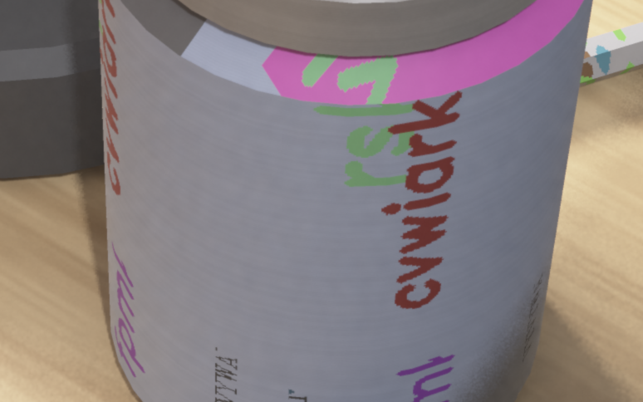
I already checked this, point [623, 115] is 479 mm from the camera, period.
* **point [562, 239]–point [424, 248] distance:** 86 mm.
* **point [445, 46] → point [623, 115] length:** 131 mm.
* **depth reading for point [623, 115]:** 479 mm.
